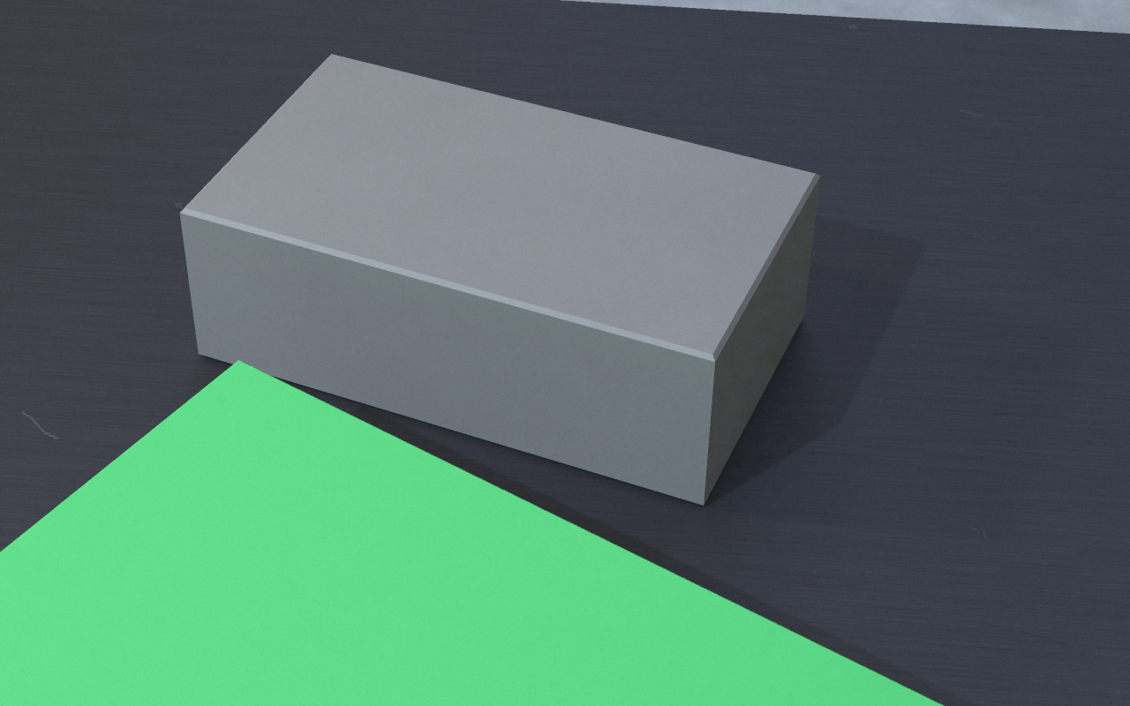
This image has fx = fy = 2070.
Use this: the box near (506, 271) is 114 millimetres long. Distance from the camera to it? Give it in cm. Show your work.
Physical span ≈ 11.4 cm (your figure)
Edges: (215, 176), (786, 347)
Span in the image = sqrt((786 - 215)^2 + (347 - 176)^2) = 596 px
Distance from the camera = focal length * physical span / span in the image = 2070 * 11.4 / 596 = 39.6 cm
